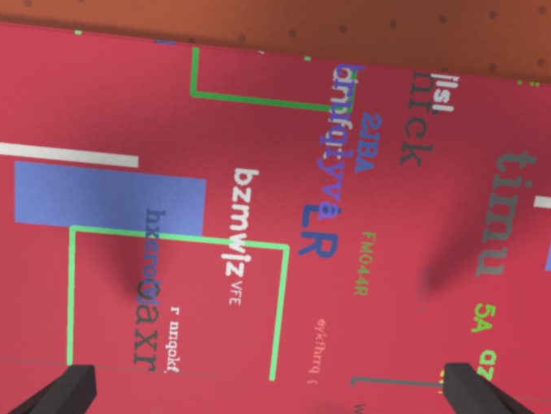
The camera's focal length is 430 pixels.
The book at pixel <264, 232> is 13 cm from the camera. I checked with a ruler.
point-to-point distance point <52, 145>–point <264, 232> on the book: 6.5 cm
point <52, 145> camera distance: 12.3 cm
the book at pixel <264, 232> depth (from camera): 13 cm
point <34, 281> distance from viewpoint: 13 cm
